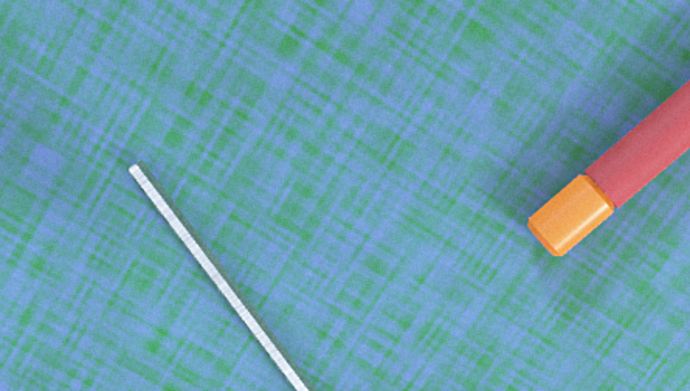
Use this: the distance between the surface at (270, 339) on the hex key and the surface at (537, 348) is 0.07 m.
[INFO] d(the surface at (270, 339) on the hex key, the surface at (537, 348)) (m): 0.07
